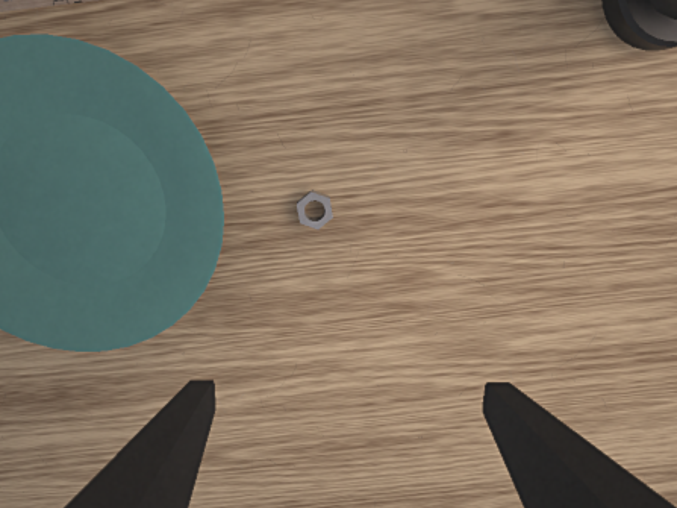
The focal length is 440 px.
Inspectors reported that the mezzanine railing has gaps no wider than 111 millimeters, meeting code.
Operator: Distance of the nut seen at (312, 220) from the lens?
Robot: The z-distance from the camera to the nut seen at (312, 220) is 336 millimeters.
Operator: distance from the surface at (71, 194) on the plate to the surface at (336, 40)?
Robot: The straight-line distance between the surface at (71, 194) on the plate and the surface at (336, 40) is 232 millimeters.
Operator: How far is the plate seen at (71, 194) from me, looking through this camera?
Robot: The plate seen at (71, 194) is at a depth of 330 millimeters.
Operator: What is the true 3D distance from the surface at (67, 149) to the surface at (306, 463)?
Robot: The vector from the surface at (67, 149) to the surface at (306, 463) has a length of 340 millimeters.
